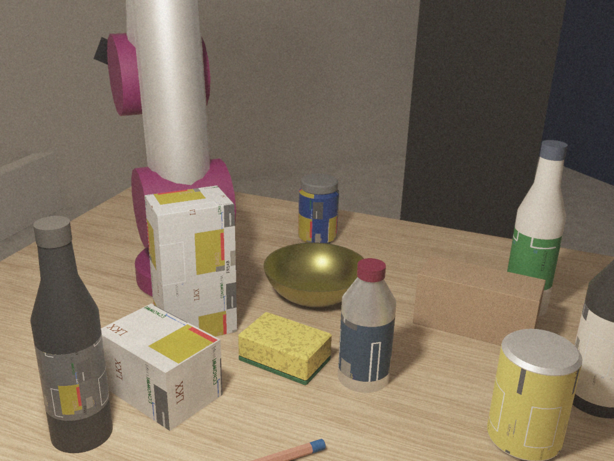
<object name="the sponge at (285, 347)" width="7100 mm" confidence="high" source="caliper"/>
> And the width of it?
Roughly 66 mm. The 7100 mm figure must have the wrong number or unit.
